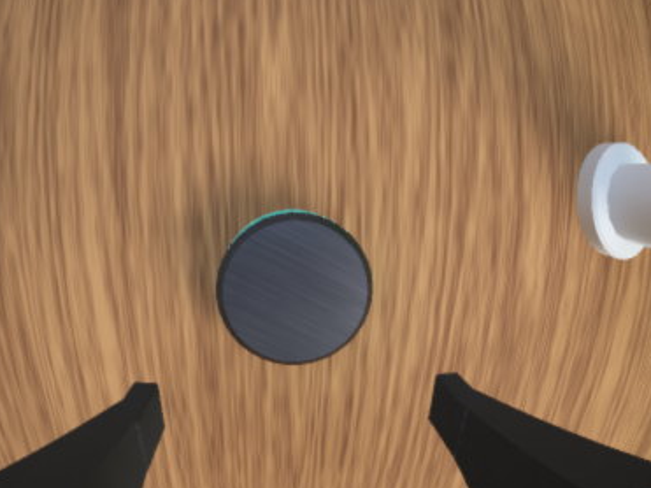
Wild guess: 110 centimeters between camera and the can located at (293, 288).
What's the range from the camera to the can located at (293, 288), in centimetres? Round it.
20 centimeters
